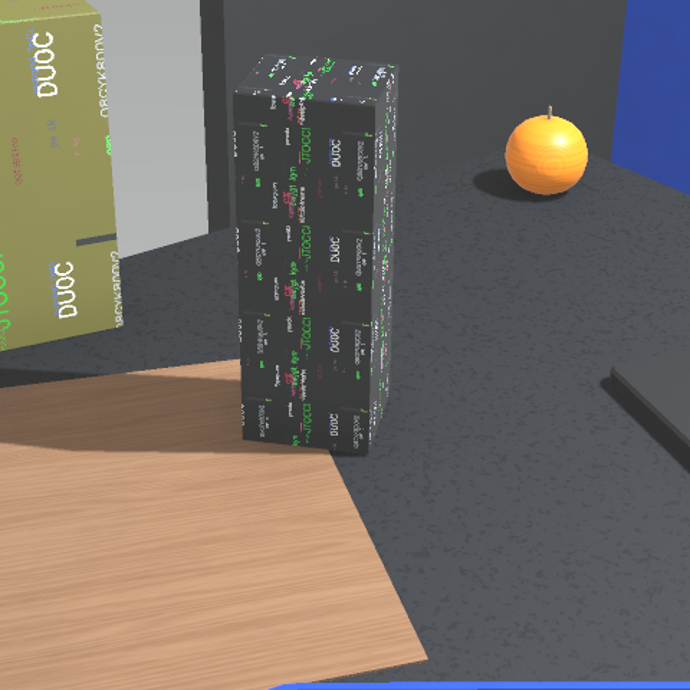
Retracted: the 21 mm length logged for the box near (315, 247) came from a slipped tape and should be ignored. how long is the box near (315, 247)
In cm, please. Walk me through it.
Distance from the camera ≈ 77.5 cm
Endpoints: (306, 446), (316, 58)
Span in the image = √((316 − 306)² + (446 − 58)²) = 388 px
Focal length ≈ 1470 px
Physical span = distance from the camera × span in the image ÷ focal length = 77.5 × 388 ÷ 1470 = 20.5 cm
